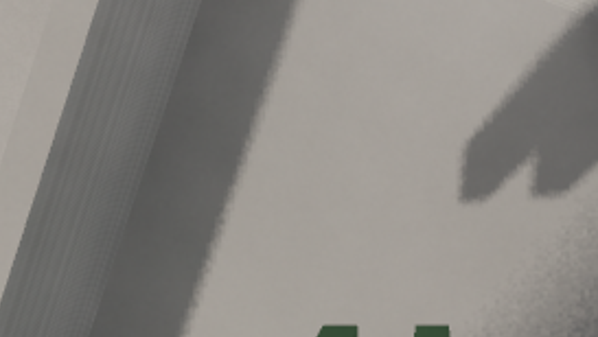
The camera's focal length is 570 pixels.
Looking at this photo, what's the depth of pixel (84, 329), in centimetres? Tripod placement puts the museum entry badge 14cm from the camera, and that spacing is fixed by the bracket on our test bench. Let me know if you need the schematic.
15.8 cm

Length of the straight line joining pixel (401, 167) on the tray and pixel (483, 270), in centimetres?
3.4 cm

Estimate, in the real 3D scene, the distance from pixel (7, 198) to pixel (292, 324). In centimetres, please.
7.1 cm

